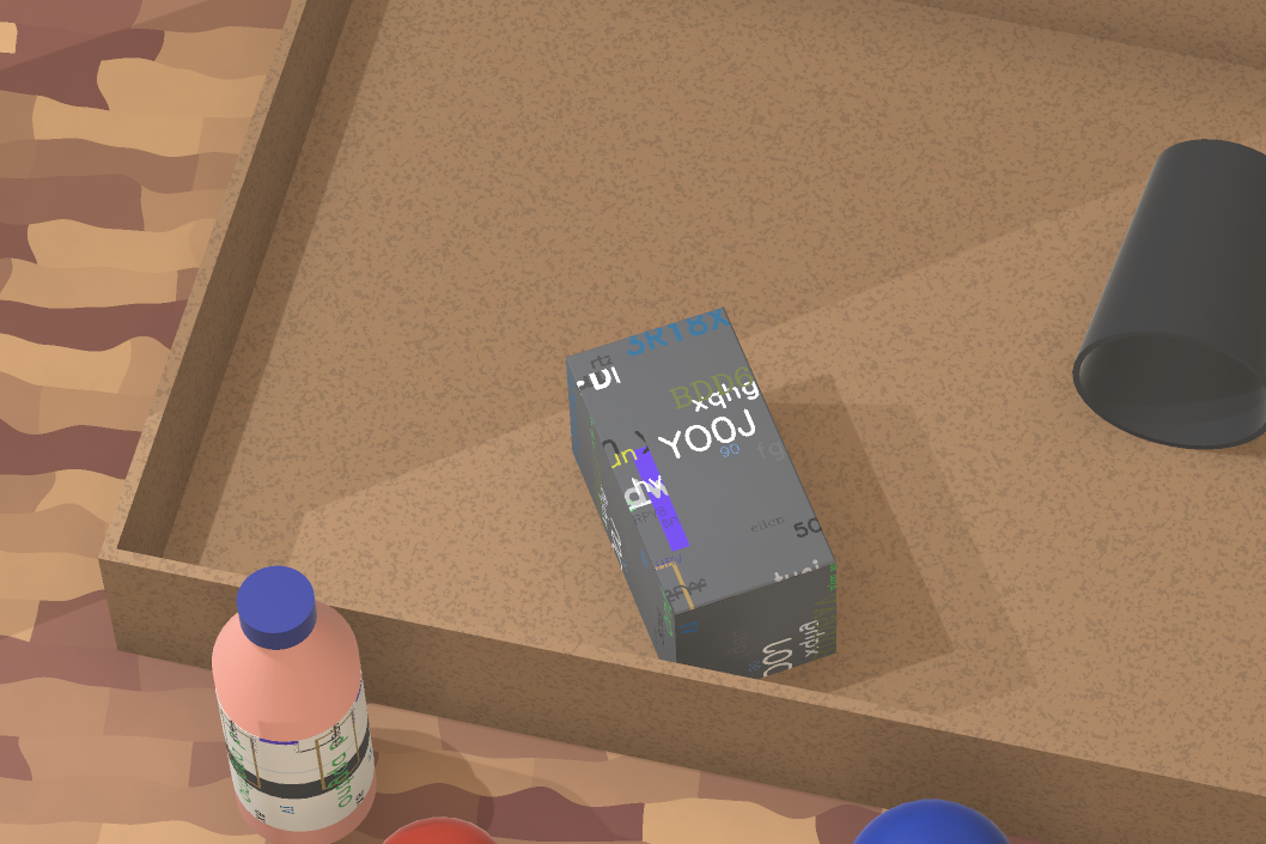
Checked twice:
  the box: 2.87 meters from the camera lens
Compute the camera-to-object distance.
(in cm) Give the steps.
Distance from the camera ≈ 287.0 cm (your figure)
There's nothing to calculate: the depth is 287.0 cm.
